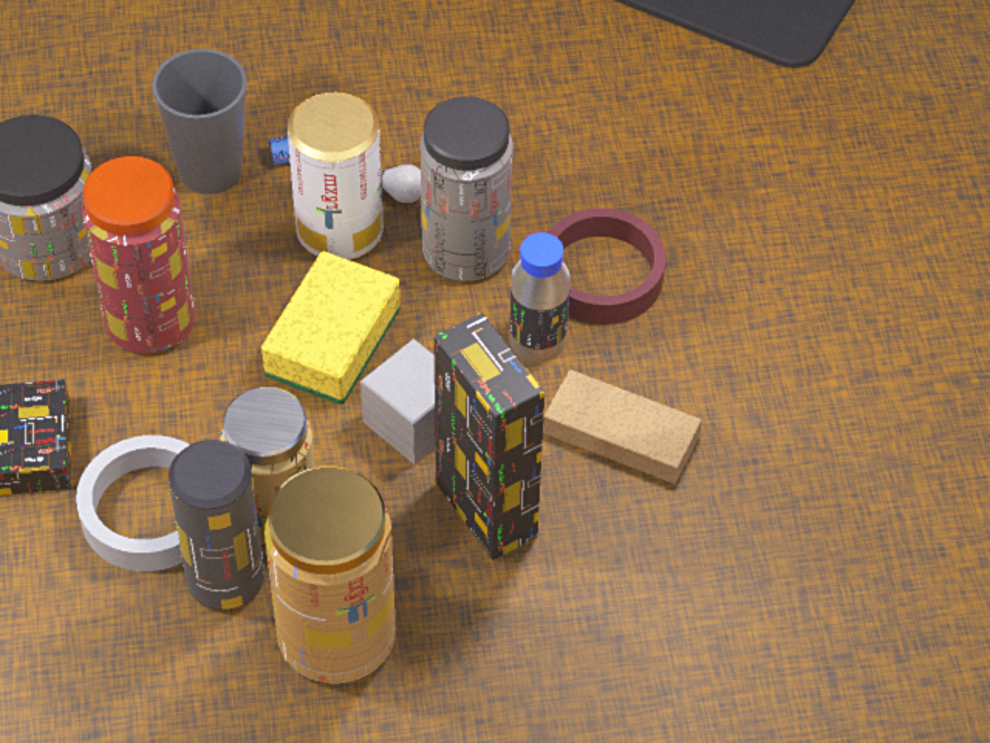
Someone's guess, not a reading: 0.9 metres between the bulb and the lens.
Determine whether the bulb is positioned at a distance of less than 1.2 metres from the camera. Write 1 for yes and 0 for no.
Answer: 0
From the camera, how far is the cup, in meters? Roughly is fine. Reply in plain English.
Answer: Looks like 1.7 metres.
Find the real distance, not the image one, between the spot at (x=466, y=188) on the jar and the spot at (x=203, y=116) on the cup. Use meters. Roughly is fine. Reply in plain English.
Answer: My estimate is 0.2 metres.
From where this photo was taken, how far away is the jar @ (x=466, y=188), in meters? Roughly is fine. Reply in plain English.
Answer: Looks like 1.7 metres.
